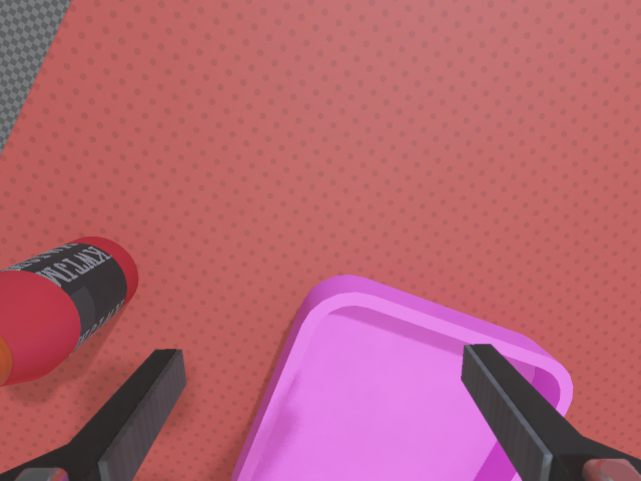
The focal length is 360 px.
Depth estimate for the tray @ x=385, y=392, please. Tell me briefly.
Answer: About 242 mm from the camera.
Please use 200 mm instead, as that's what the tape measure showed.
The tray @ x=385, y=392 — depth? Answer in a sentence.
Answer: No need to estimate: it's 200 mm.
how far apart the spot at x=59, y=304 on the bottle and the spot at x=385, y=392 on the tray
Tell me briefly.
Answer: 158 mm
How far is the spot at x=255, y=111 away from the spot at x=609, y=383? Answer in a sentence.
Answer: It comes to 244 mm.
